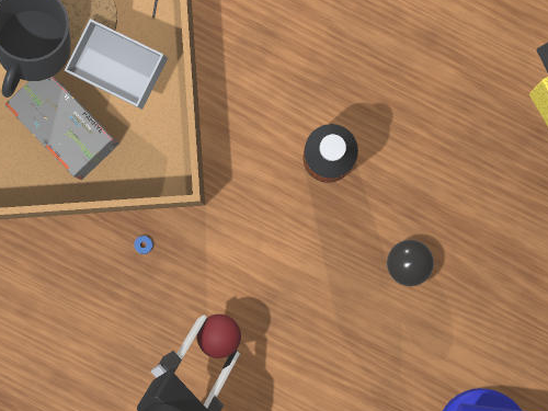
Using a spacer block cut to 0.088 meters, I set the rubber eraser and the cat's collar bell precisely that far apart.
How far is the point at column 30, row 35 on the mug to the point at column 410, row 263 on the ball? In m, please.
Around 0.54 meters.
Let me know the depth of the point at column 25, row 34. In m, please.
Around 1.75 meters.
